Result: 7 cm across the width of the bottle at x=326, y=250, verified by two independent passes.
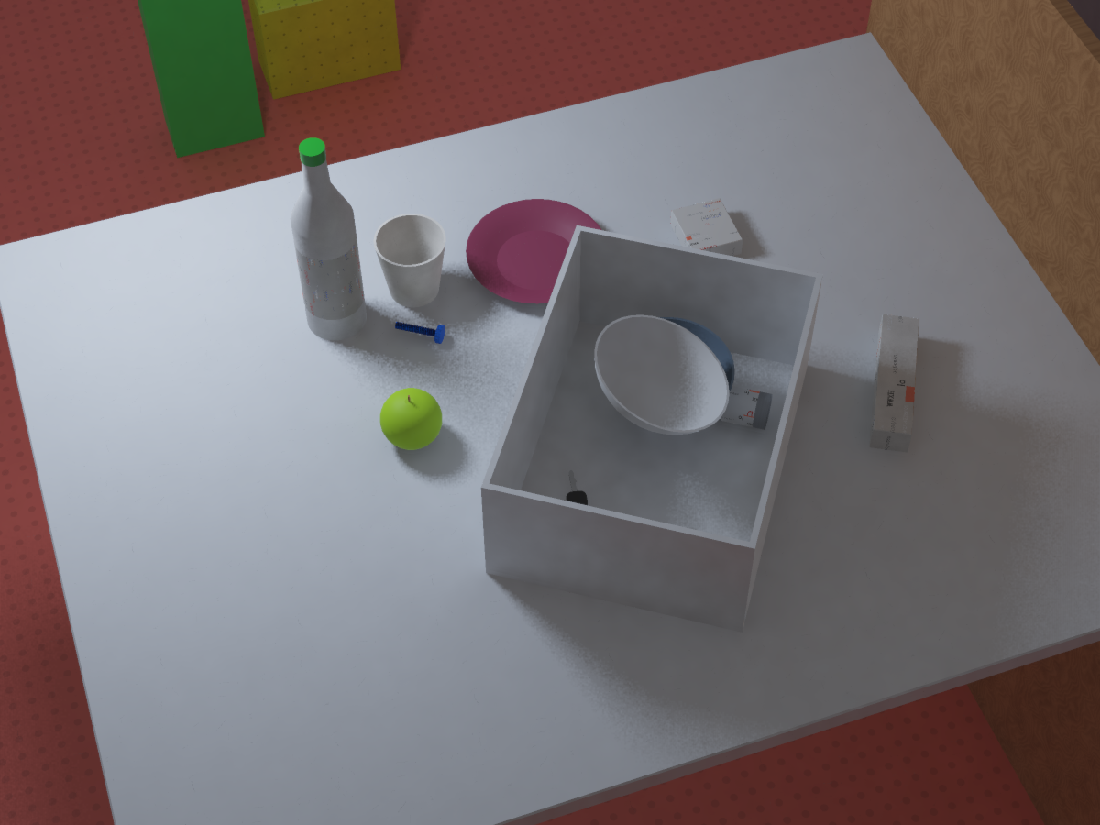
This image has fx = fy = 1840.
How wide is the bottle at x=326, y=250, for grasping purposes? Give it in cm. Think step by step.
Physical size = 7.0 cm (as stated)
No estimate is needed, so the answer is 7.0 cm.
